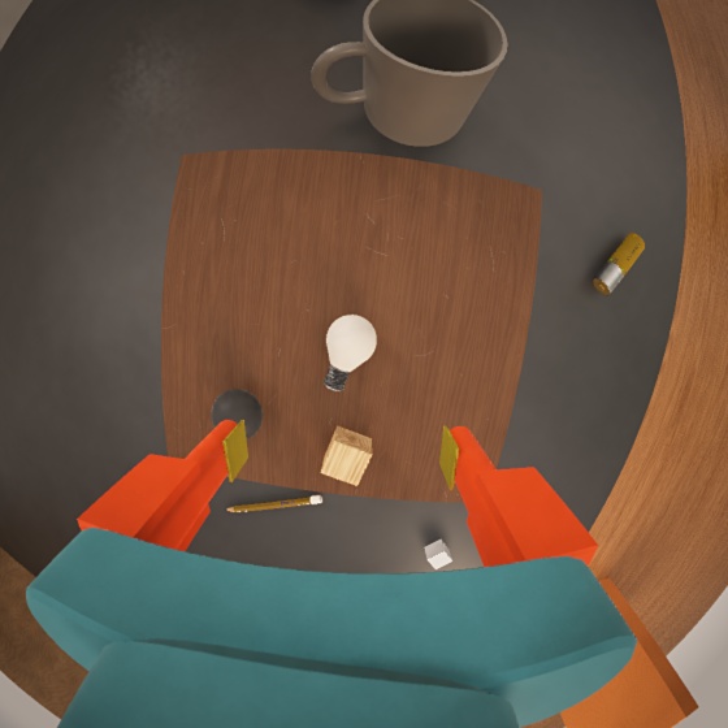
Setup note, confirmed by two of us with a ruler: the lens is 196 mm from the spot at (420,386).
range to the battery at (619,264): 165 mm
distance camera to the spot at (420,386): 196 mm
